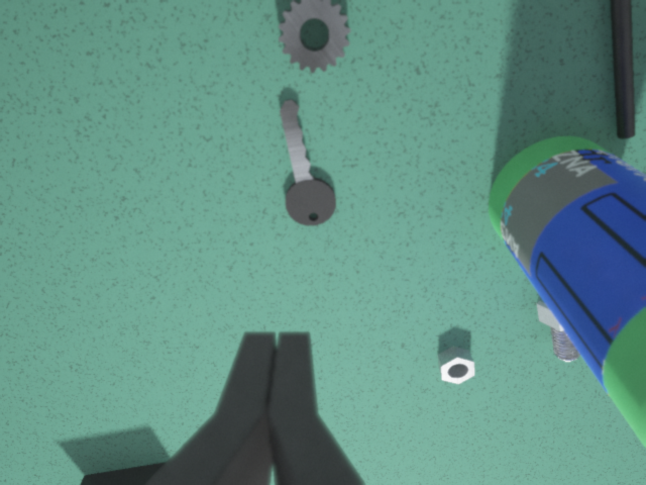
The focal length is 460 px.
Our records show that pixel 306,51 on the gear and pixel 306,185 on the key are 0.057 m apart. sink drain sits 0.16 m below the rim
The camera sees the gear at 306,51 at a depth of 0.169 m.
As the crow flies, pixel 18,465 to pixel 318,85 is 0.321 m.
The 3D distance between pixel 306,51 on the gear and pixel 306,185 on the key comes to 0.057 m.
